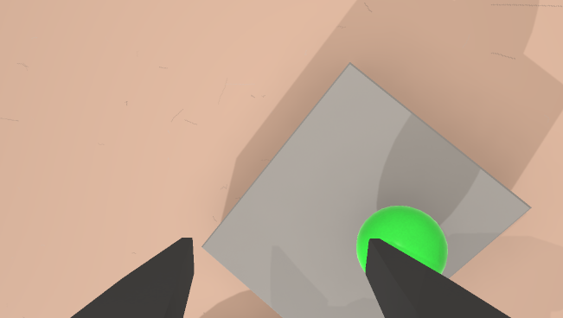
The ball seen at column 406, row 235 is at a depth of 16.6 cm.
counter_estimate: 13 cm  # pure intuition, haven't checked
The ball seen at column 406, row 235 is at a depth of 16.6 cm.
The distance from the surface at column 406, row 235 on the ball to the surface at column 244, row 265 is 9.9 cm.
